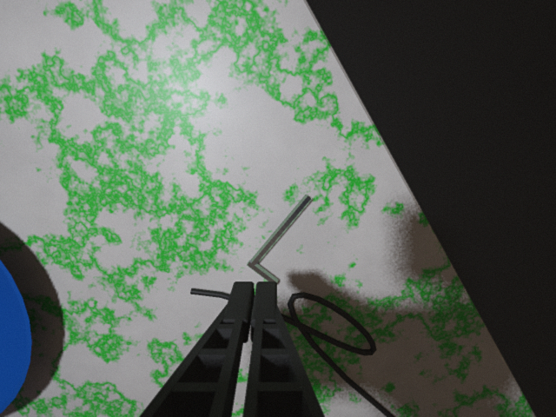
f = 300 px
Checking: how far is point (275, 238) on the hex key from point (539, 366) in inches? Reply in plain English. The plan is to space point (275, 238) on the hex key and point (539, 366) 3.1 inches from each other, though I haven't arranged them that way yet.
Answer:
Just about 67.3 inches.
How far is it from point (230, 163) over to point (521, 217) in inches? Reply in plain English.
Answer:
Just about 54.5 inches.
